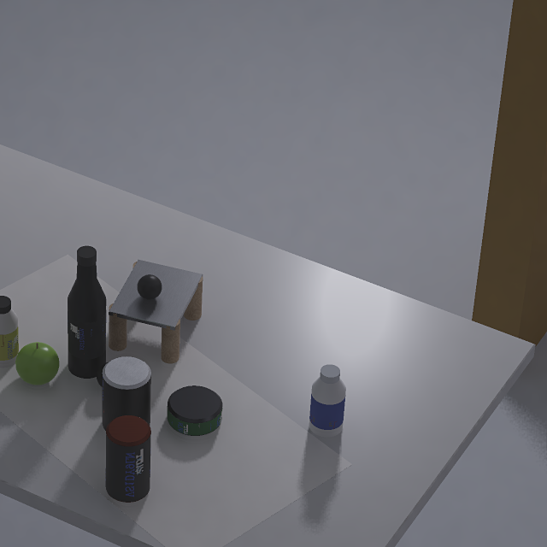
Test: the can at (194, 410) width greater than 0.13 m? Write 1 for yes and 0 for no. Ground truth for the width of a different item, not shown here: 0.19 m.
0
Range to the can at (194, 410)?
About 3.65 m
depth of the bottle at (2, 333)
About 3.73 m
